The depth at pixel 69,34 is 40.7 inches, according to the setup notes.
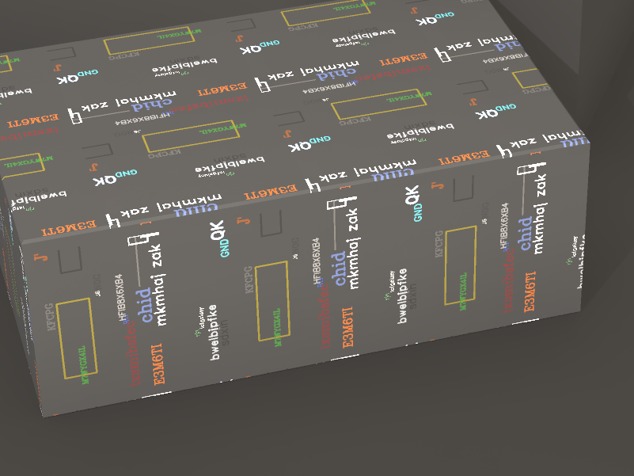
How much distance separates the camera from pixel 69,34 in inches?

40.7 inches

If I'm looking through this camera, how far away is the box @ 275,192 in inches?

31.8 inches

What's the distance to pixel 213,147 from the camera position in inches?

32.8 inches

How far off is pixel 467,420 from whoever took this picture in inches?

32.6 inches

